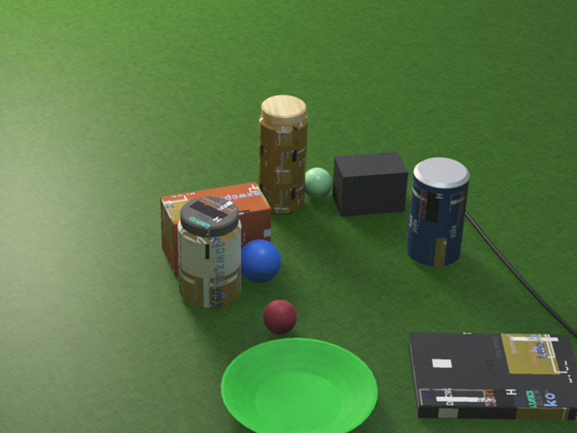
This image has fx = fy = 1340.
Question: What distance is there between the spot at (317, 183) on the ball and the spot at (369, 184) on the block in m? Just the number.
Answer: 0.07

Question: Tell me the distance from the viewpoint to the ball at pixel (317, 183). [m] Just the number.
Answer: 1.72

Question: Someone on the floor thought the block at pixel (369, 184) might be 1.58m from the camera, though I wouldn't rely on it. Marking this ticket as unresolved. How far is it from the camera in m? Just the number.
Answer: 1.69

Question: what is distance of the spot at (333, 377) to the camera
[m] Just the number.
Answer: 1.44

